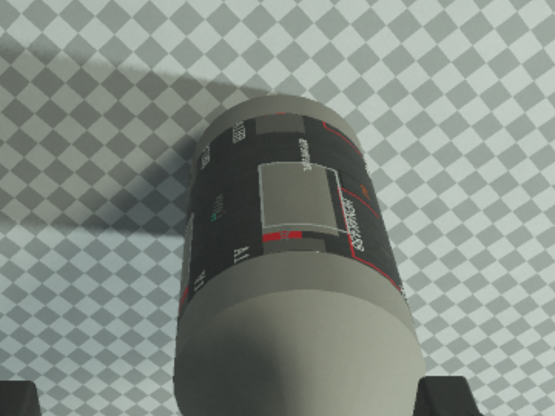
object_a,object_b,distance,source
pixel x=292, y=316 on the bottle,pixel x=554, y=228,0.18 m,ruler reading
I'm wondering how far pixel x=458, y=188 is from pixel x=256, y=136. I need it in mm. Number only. 98
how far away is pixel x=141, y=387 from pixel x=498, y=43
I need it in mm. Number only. 226
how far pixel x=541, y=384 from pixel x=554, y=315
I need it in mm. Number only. 46
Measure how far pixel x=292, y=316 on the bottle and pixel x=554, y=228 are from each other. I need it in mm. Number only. 180
